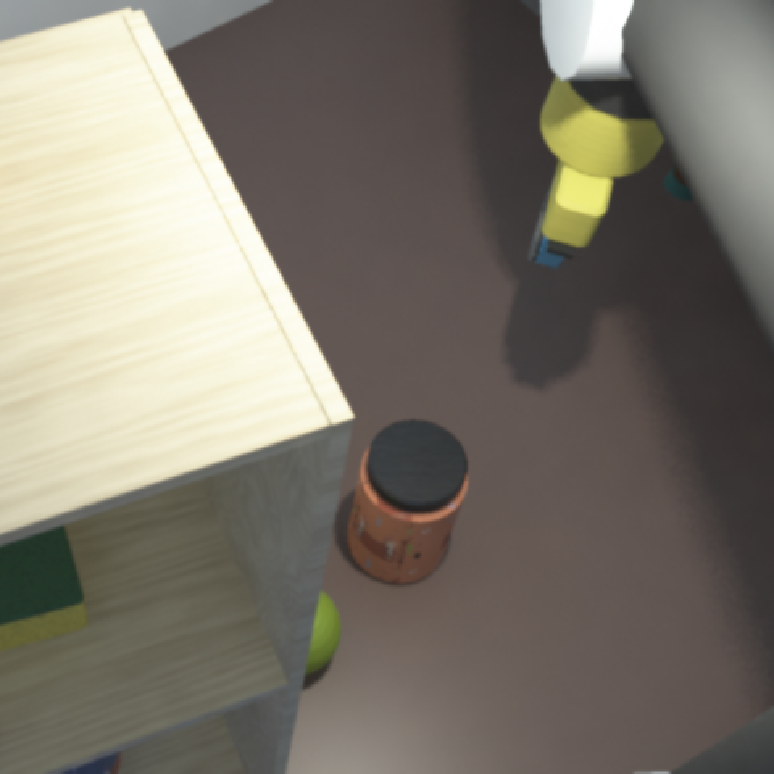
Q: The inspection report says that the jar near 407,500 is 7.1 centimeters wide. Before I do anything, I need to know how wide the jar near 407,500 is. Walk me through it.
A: Real span = 7.1 cm (given)
No estimate is needed, so the answer is 7.1 cm.
